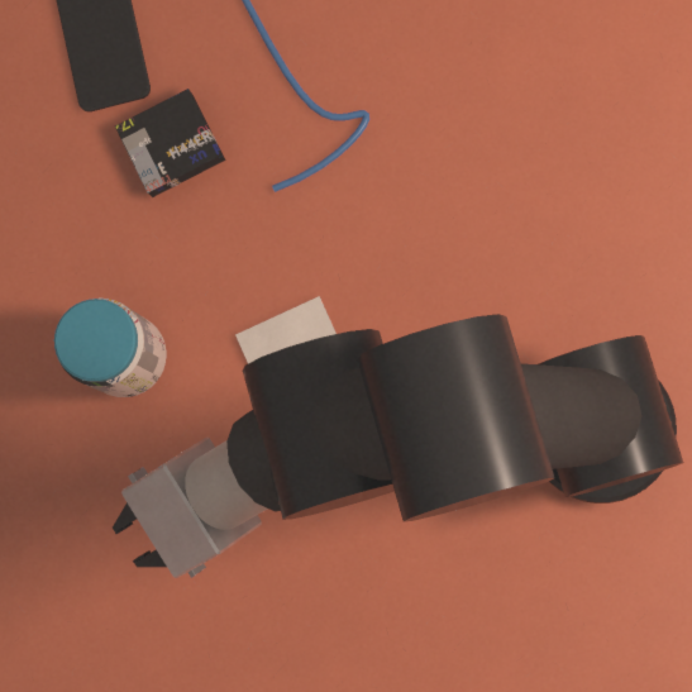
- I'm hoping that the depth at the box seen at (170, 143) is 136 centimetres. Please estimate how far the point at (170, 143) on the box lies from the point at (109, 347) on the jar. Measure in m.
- Estimated: 0.23m.
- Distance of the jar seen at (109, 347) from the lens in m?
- Estimated at 1.71m.
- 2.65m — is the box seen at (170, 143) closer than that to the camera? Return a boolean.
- true
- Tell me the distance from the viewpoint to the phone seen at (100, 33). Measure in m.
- Close to 1.87m.
